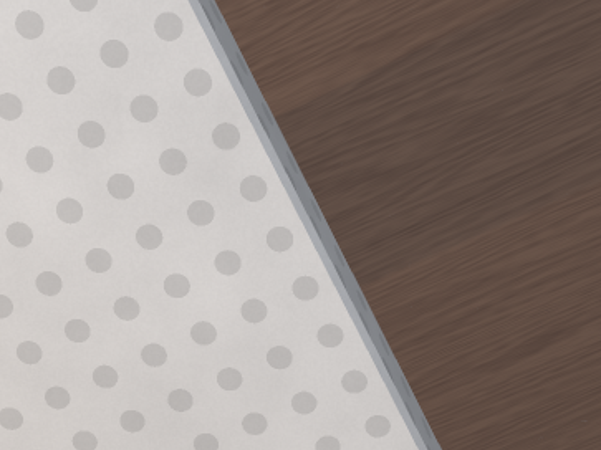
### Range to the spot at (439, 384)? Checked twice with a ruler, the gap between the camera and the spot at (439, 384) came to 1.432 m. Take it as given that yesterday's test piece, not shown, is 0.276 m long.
1.432 m

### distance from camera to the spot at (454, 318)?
roughly 1.394 m

